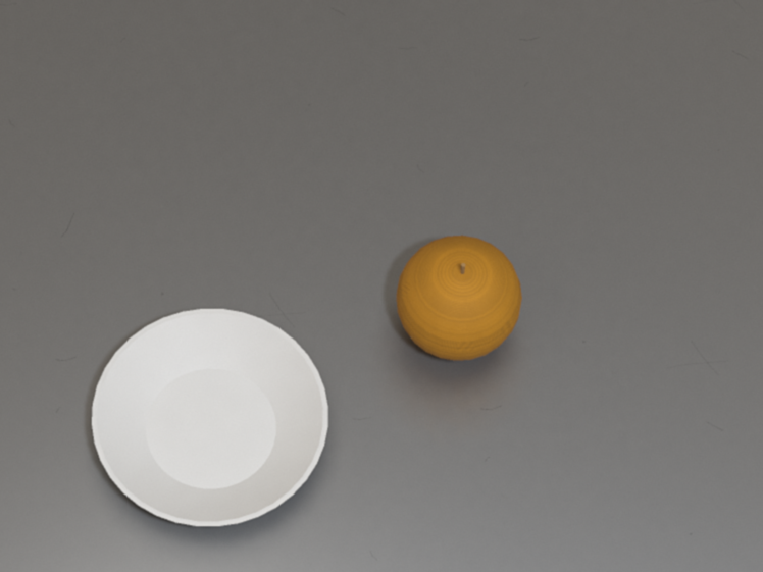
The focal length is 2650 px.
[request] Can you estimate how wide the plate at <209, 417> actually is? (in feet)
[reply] 0.5 feet
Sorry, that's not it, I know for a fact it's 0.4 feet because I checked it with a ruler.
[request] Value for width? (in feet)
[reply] 0.4 feet
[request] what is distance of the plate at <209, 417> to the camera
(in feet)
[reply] 4.5 feet
